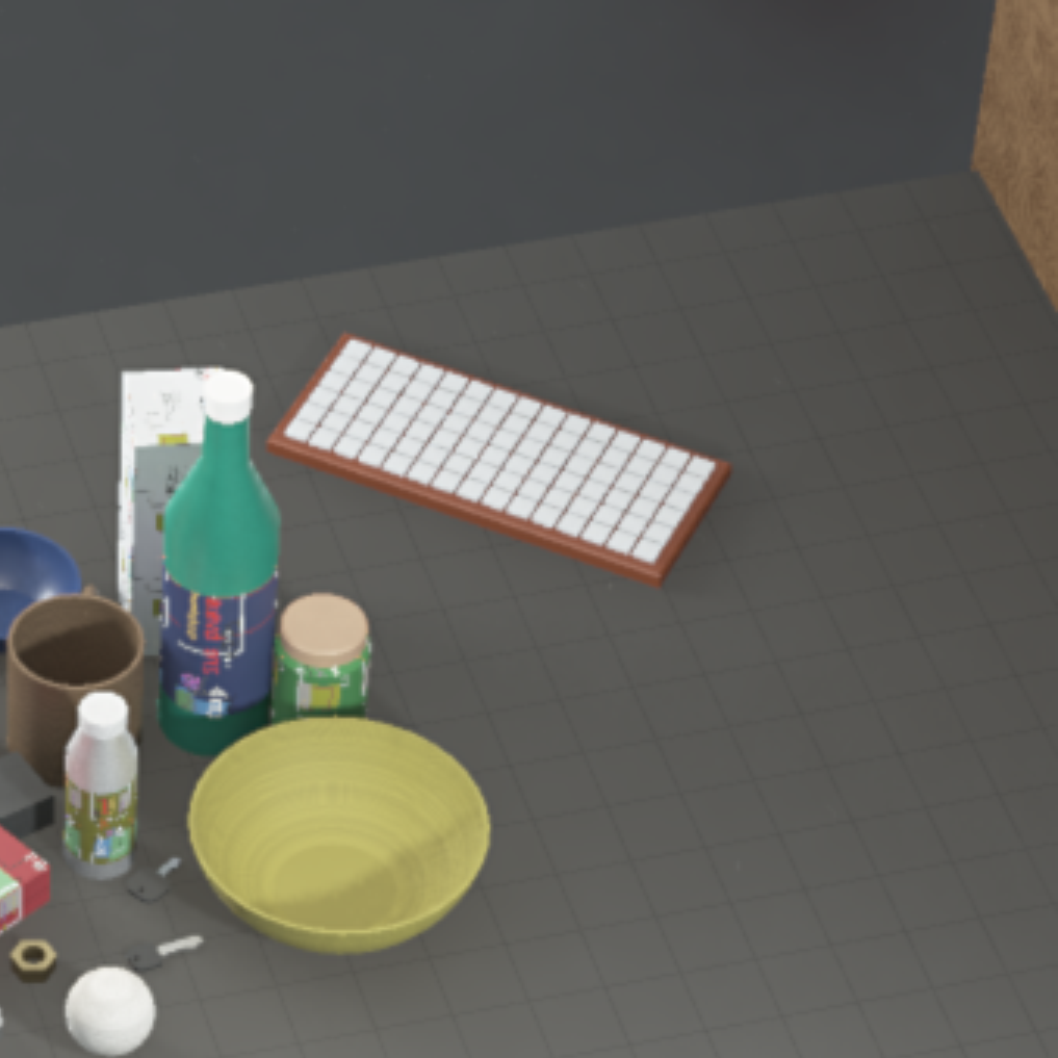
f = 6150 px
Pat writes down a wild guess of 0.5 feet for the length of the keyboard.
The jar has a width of 0.2 feet.
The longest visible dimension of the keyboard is 1 foot.
